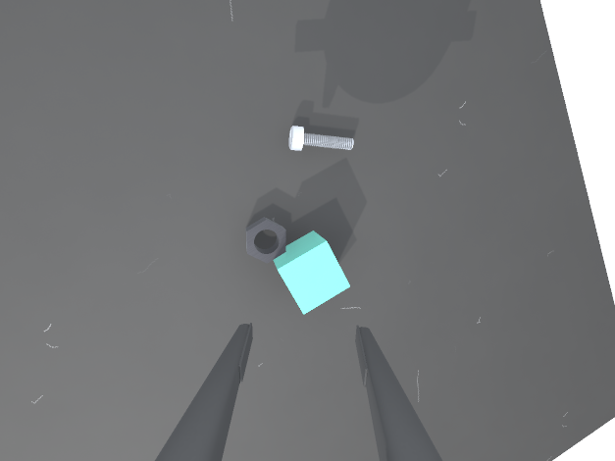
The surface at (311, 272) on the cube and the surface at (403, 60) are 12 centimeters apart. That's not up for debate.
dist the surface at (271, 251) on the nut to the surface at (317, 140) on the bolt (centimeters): 6
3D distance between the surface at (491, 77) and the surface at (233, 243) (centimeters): 17
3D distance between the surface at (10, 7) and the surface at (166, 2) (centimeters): 6
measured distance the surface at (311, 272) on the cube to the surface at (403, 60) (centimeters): 12
